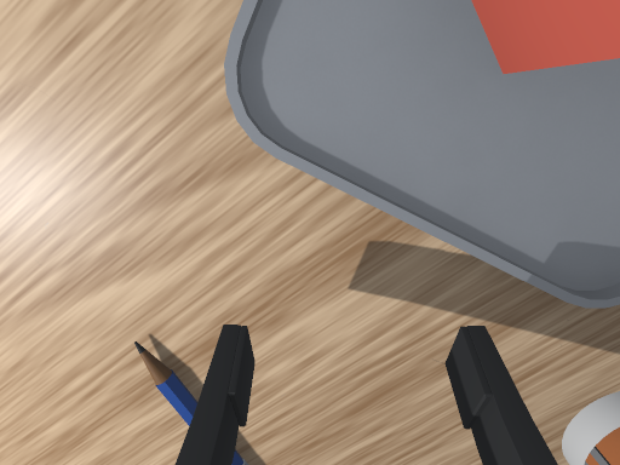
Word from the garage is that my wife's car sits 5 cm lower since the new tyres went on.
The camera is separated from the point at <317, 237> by 15 cm.
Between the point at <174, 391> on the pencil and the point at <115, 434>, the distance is 5 cm.
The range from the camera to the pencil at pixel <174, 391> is 16 cm.
